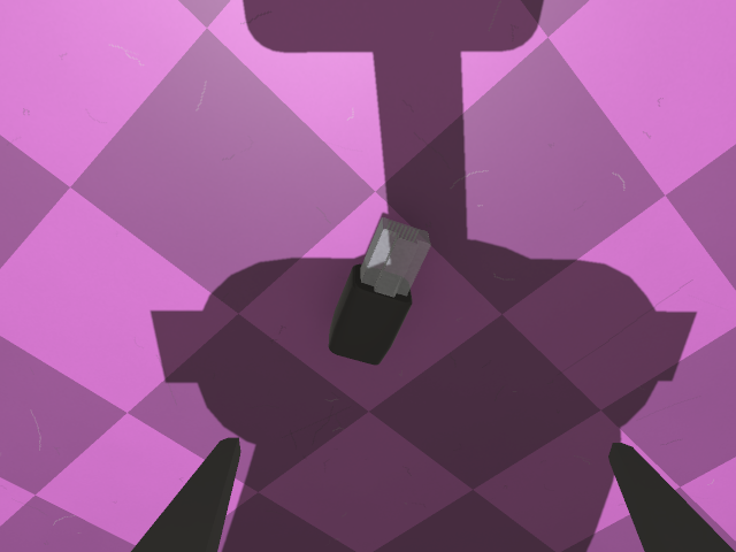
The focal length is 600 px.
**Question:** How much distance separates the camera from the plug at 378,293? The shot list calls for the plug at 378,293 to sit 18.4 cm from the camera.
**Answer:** about 13.8 cm

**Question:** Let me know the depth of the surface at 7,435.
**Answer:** about 17.5 cm

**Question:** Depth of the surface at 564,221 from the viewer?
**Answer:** about 14.3 cm

